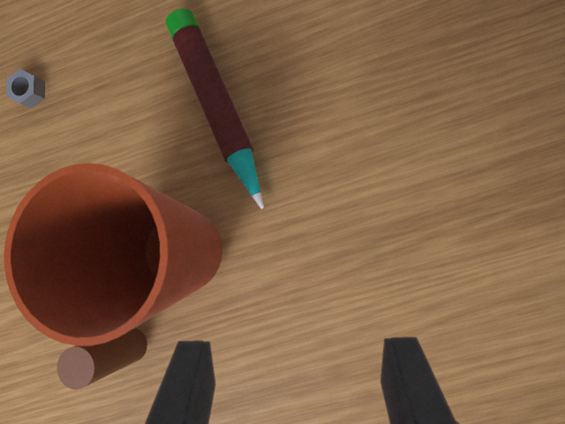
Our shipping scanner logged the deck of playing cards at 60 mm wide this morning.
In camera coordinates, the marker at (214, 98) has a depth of 249 mm.
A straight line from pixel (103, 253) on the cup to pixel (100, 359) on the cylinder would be 51 mm long.
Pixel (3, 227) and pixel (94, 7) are 151 mm apart.
